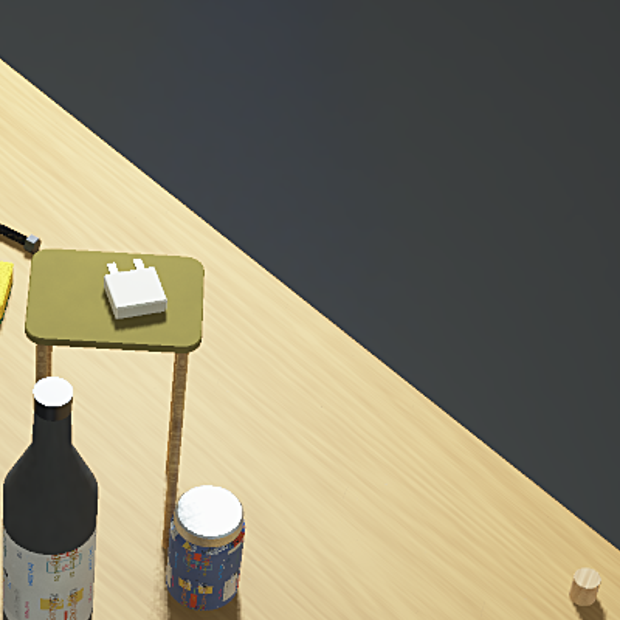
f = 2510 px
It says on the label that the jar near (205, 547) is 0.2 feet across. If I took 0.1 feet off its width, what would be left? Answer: 0.1 feet
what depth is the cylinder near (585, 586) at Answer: about 7.2 feet
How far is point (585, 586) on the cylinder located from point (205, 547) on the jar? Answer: about 1.1 feet
